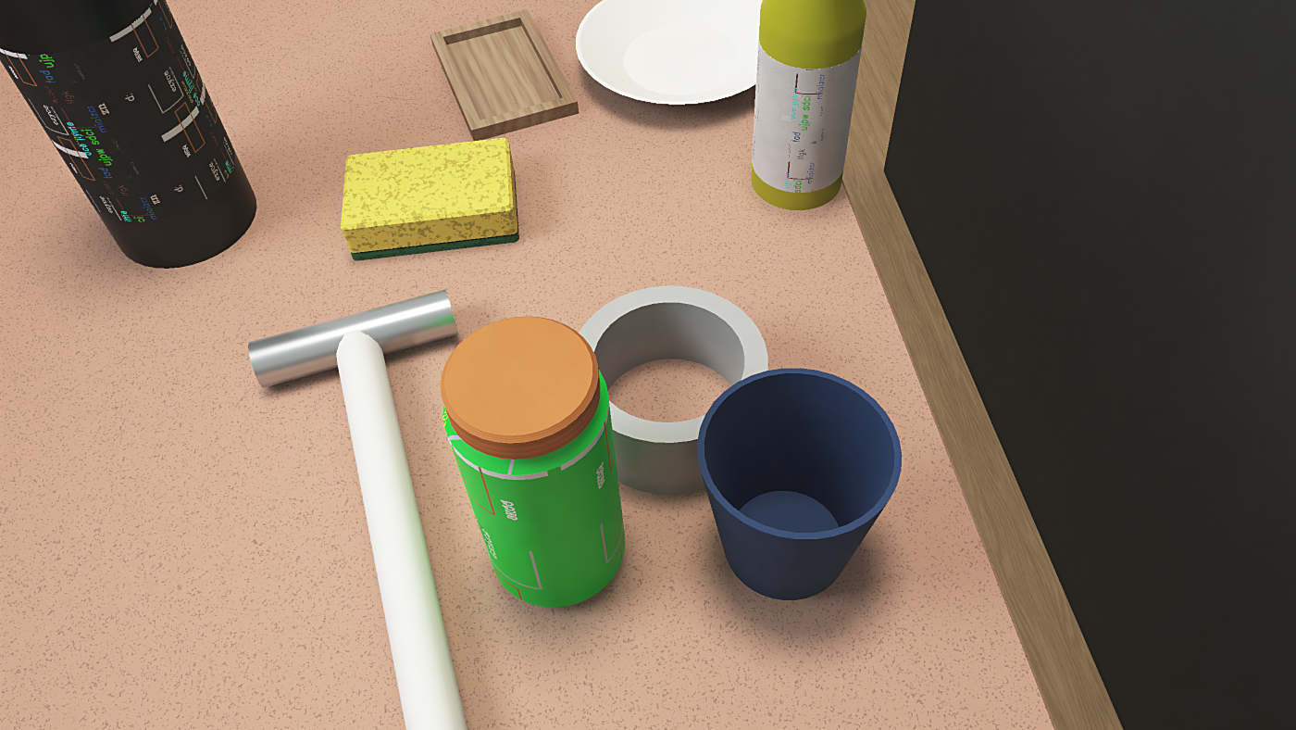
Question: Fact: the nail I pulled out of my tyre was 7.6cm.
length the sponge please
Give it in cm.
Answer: 10.3

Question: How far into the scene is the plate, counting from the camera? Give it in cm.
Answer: 74.2

